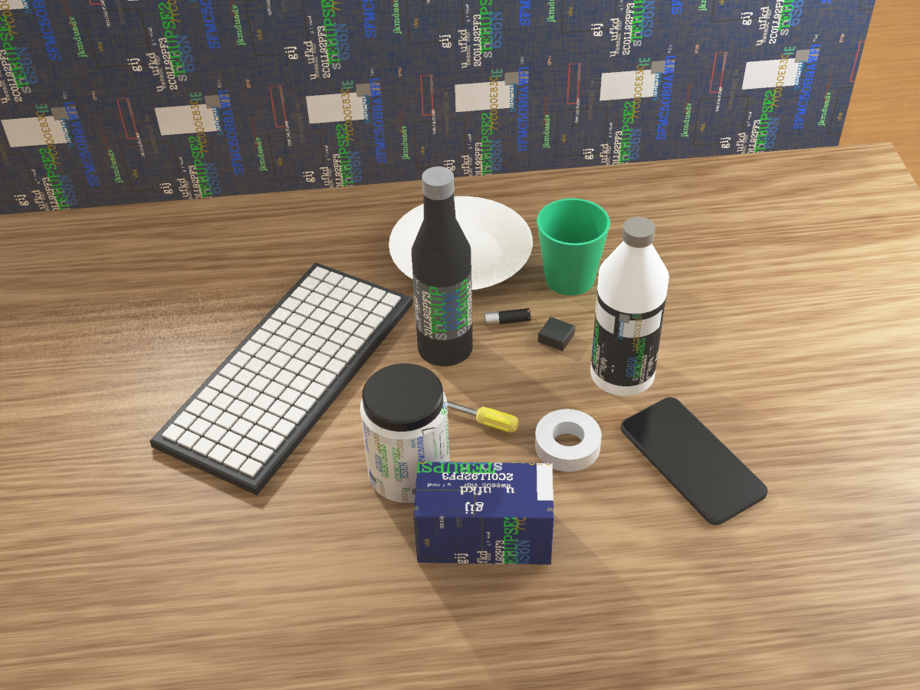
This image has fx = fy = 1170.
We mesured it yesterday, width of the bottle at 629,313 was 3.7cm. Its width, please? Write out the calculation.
Physical size = 3.7 cm (as stated)
So the width is 3.7 cm.
